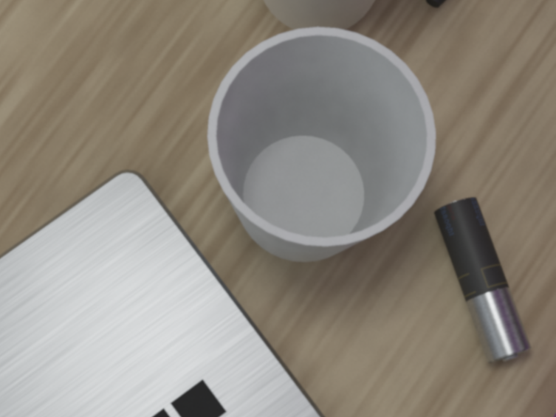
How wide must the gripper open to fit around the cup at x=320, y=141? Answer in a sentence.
The cup at x=320, y=141 has a width of 0.08 m.
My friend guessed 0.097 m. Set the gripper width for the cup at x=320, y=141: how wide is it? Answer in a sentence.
The cup at x=320, y=141 has a width of 0.08 m.
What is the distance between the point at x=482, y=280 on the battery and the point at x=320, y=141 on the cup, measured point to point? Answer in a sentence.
The straight-line distance between the point at x=482, y=280 on the battery and the point at x=320, y=141 on the cup is 0.088 m.
